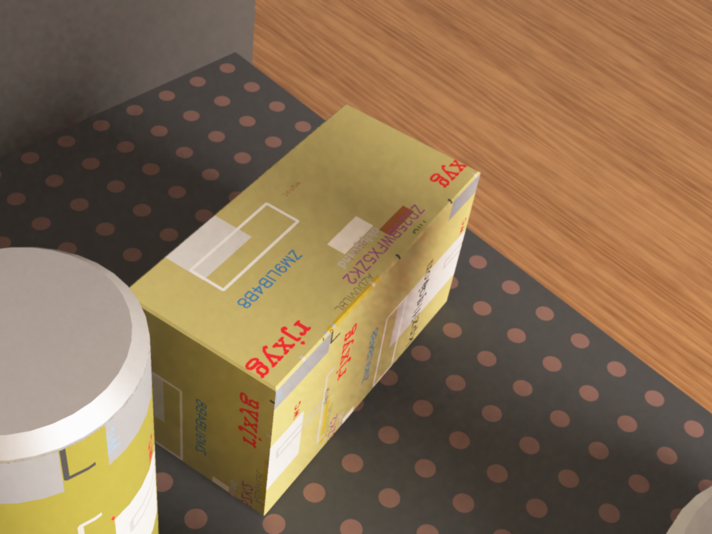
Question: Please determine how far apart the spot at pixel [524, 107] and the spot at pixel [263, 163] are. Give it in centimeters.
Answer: From the spot at pixel [524, 107] to the spot at pixel [263, 163] it is 130.2 cm.

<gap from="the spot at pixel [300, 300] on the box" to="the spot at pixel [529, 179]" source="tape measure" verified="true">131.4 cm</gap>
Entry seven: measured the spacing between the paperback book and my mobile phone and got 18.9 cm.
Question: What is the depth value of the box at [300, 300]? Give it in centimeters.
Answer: In camera coordinates, the box at [300, 300] has a depth of 33.8 cm.

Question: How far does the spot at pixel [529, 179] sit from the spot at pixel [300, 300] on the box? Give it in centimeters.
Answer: Straight-line distance, the spot at pixel [300, 300] on the box to the spot at pixel [529, 179]: 131.4 cm.

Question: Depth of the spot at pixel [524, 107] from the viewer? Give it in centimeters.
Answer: Along the camera's viewing axis, the spot at pixel [524, 107] is 173.4 cm out.

